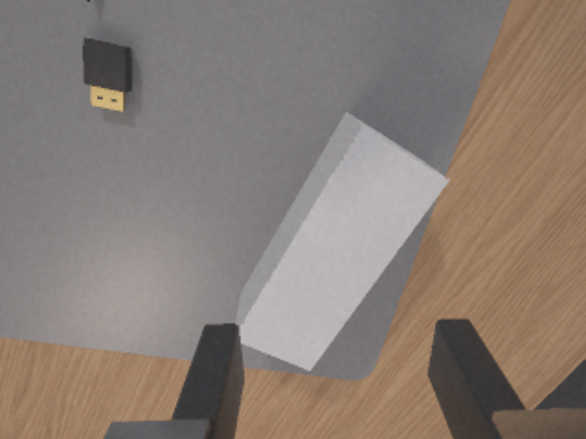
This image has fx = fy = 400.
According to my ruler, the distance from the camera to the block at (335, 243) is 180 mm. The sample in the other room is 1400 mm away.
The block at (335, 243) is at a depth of 180 mm.
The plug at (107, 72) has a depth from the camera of 193 mm.
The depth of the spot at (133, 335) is 253 mm.
